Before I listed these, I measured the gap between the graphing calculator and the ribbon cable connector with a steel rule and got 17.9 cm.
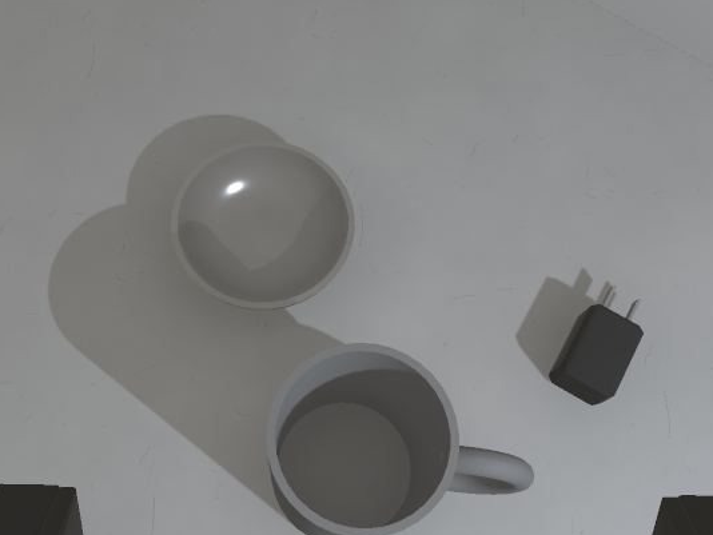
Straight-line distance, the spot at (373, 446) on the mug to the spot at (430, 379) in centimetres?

About 9.5 cm.

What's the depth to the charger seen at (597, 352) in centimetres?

About 36.8 cm.

